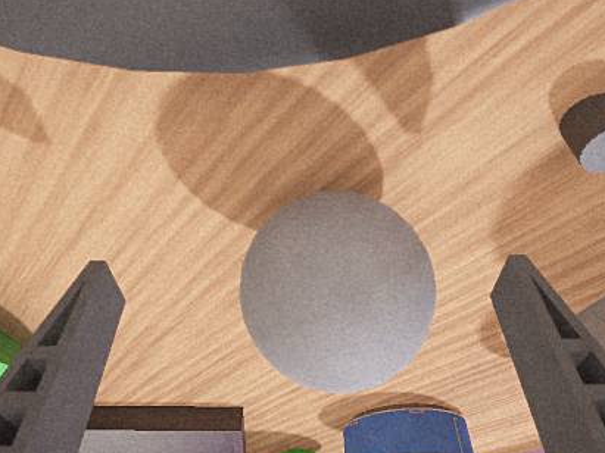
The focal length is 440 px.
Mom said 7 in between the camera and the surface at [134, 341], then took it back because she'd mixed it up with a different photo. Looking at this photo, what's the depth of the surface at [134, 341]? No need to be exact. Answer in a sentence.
The surface at [134, 341] sits 9 in from the camera.
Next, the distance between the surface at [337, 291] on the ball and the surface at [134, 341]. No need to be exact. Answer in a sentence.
The Euclidean distance from the surface at [337, 291] on the ball to the surface at [134, 341] measures 6 in.
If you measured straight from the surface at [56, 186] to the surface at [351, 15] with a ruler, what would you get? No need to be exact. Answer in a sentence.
The Euclidean distance from the surface at [56, 186] to the surface at [351, 15] measures 4 in.
